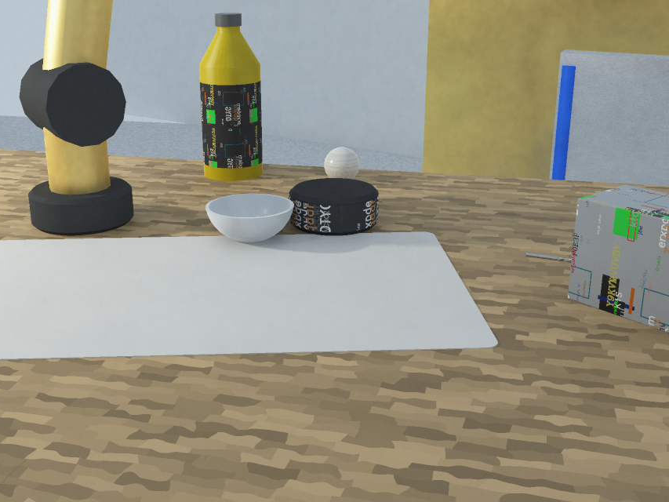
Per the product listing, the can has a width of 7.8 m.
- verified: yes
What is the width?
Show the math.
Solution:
7.8 m can't be right, so I'll go by the picture.
Depth ≈ 79.8 cm
Edges: (293, 207), (377, 207)
Size in the image = 377 - 293 = 84 px
Focal length ≈ 860 px
True size = depth × size in the image / focal length = 79.8 × 84 / 860 = 7.8 cm
